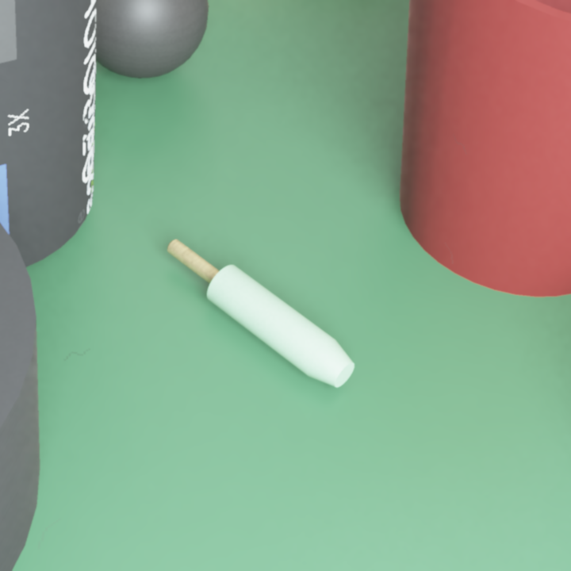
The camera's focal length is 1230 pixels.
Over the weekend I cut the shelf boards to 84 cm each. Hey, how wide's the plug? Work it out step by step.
Distance from the camera ≈ 29.5 cm
Edges: (245, 328), (271, 293)
Size in pixels = sqrt((271 - 245)^2 + (328 - 293)^2) = 44 px
Actual size = distance from the camera * size in pixels / focal length = 29.5 * 44 / 1230 = 1.1 cm
